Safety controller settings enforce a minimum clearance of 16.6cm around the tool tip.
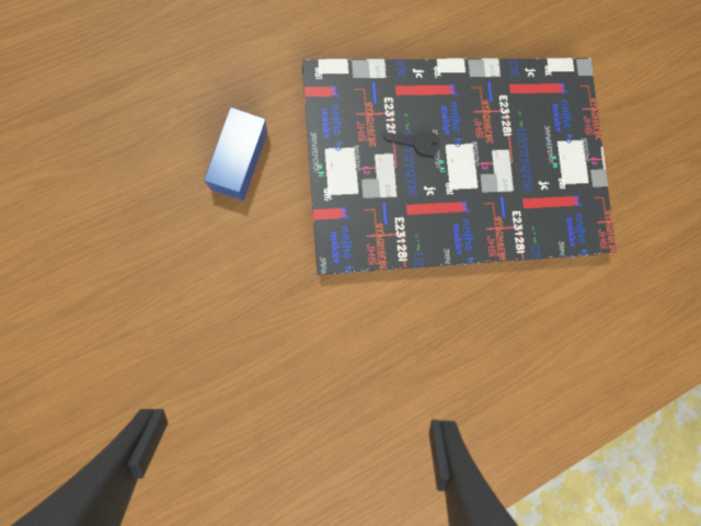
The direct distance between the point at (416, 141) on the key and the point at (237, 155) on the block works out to 13.5cm.
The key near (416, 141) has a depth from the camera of 32.4cm.
